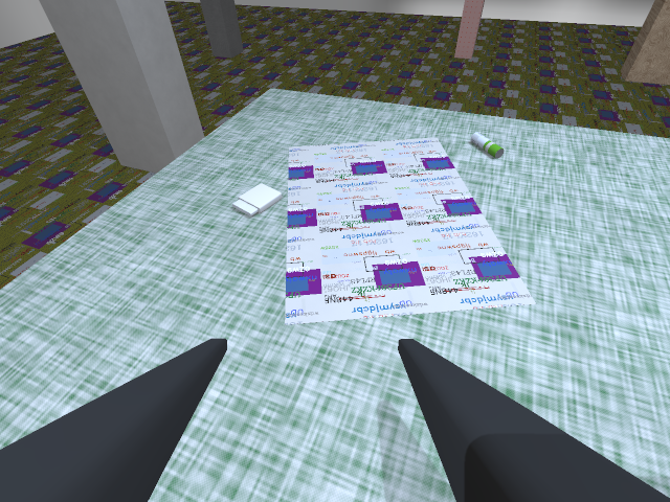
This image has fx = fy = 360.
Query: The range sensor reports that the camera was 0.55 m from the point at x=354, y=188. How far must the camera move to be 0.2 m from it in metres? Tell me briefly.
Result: Going by the figure you gave, it's 0.35 m.
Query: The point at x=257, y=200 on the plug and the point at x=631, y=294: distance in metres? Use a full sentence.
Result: Taking depth into account, the point at x=257, y=200 on the plug and the point at x=631, y=294 are 0.465 m apart.
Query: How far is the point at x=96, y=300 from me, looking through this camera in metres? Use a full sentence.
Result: In camera coordinates, the point at x=96, y=300 has a depth of 0.408 m.
